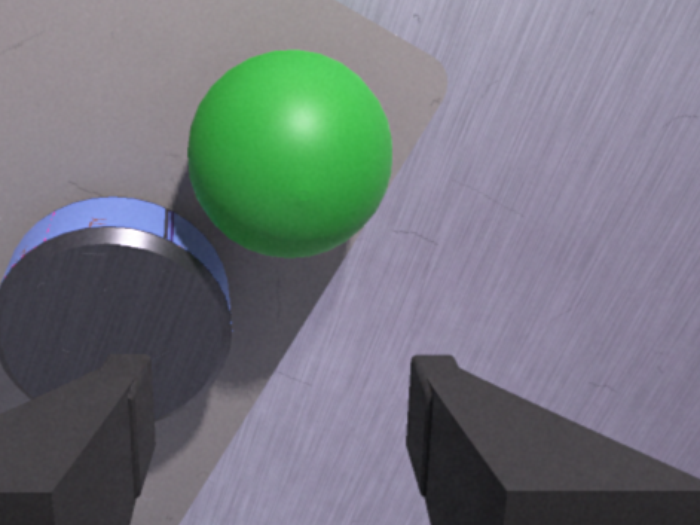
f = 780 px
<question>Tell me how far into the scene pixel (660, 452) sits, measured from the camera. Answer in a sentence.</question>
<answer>Its depth is about 0.401 m.</answer>
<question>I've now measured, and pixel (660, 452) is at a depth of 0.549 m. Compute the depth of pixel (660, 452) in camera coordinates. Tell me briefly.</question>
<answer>0.549 m from the camera.</answer>
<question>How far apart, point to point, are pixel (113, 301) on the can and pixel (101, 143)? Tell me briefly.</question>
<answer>Straight line: 0.078 m.</answer>
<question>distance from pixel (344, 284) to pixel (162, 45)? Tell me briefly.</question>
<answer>Straight line: 0.161 m.</answer>
